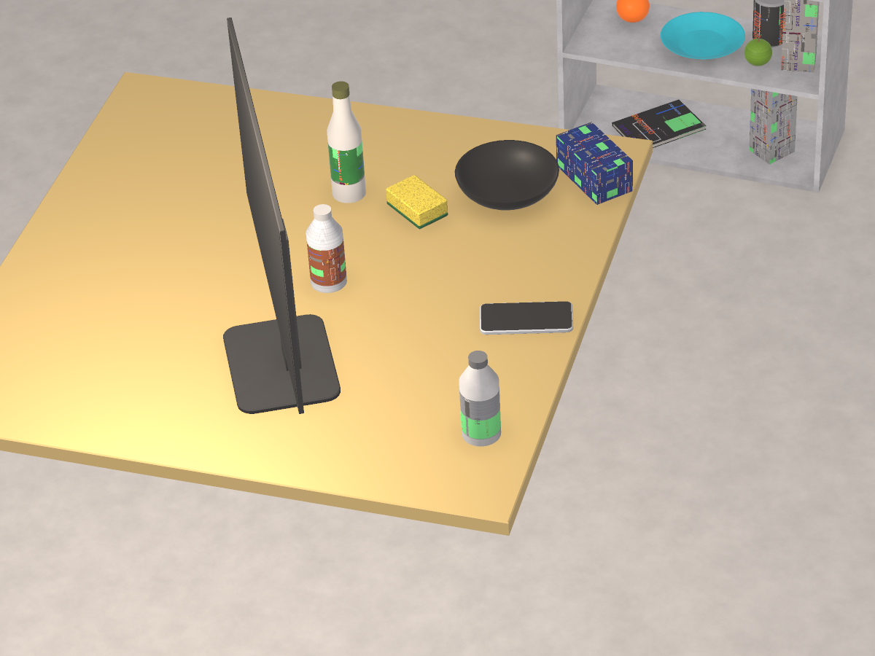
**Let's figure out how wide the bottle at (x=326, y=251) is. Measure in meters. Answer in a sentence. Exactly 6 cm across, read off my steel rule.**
I'll go with the given 0.06 m.

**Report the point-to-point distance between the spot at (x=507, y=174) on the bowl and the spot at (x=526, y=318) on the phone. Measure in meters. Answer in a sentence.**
It comes to 0.41 m.

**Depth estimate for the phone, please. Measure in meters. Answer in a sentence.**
That's 4.51 m.

